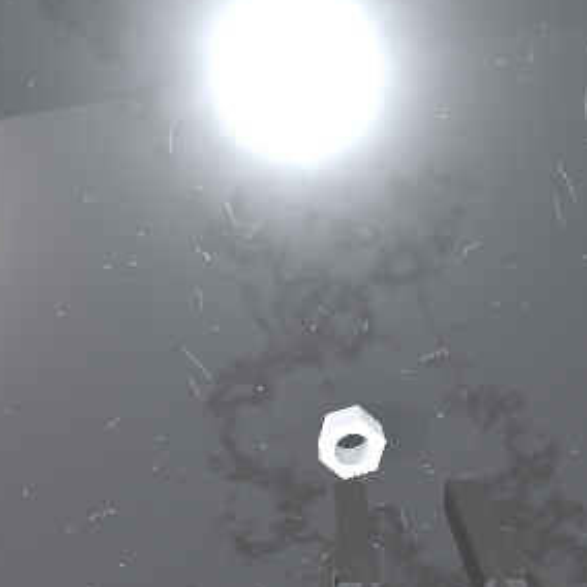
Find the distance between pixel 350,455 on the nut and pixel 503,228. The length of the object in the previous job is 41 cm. It comes to 11.9 cm.
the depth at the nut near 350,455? I'd say 23.5 cm.
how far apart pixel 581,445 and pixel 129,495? I'd say 21.4 cm.
